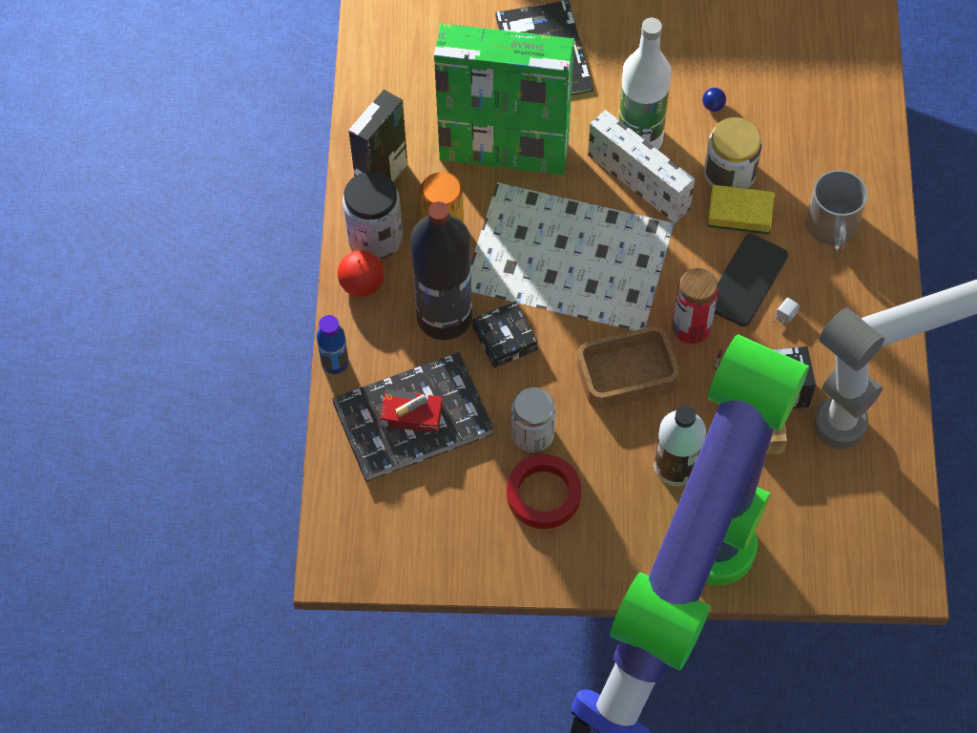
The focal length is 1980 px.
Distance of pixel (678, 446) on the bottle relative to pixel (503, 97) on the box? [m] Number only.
0.63

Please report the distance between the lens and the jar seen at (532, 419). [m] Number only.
2.93

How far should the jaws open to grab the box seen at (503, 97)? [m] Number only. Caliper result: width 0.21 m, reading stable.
0.21

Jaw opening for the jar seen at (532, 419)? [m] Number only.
0.06

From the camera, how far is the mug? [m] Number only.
3.21

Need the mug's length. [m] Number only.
0.12

